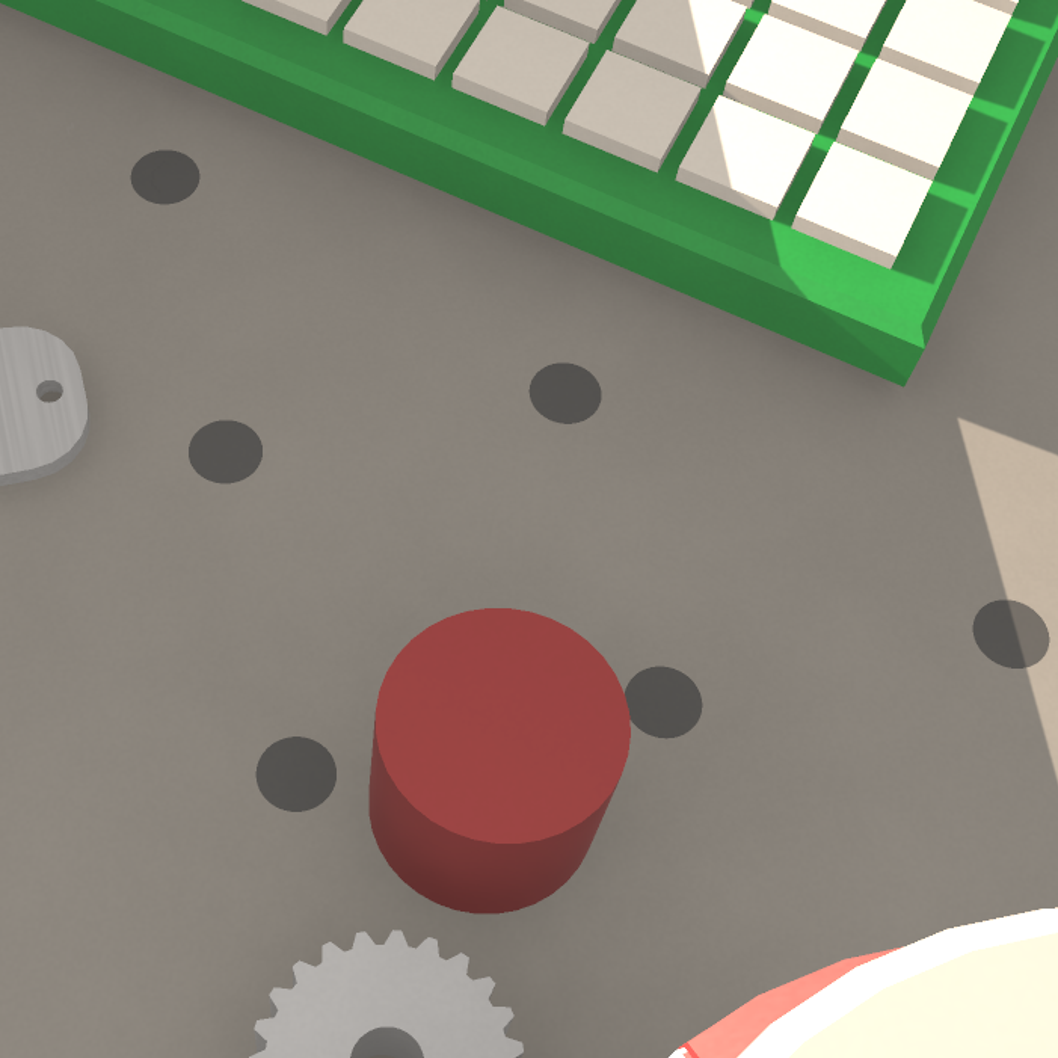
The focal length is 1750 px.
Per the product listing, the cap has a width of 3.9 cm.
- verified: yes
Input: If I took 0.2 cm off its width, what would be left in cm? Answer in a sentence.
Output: That comes to 3.7 cm.
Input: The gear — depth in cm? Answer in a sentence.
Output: That's 27.5 cm.
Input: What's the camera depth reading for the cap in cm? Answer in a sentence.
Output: The camera is 27.5 cm from the cap.
